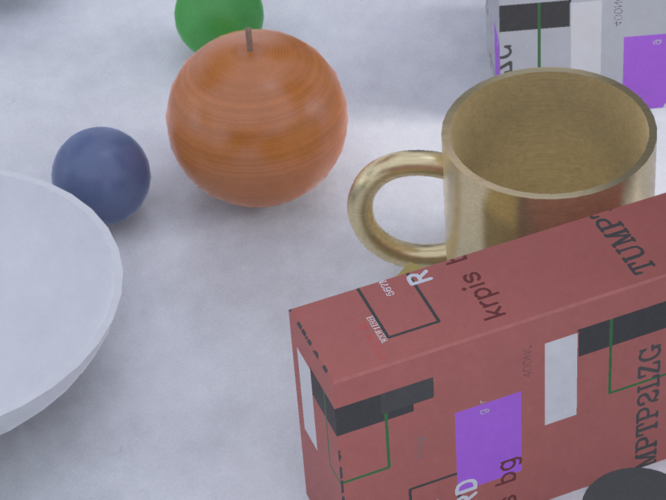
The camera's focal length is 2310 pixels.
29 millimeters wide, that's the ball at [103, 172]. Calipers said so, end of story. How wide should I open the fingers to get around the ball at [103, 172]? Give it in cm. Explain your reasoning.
True size = 2.9 cm (as stated)
Answer: 2.9 cm
